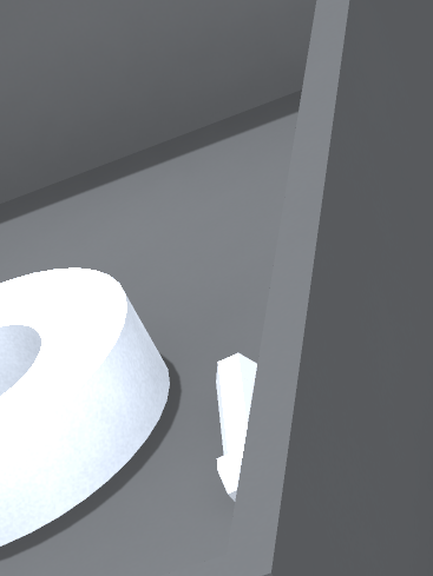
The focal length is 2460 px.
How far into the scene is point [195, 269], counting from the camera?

The distance from the camera to point [195, 269] is 52.7 cm.

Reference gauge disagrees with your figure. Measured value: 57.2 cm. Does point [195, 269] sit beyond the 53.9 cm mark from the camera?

Yep.

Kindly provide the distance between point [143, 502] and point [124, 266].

In the real scene, point [143, 502] and point [124, 266] are separated by 10.7 cm, point to point.

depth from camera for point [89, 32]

The camera is separated from point [89, 32] by 62.7 cm.

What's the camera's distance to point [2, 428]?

Point [2, 428] has a depth from the camera of 50.3 cm.

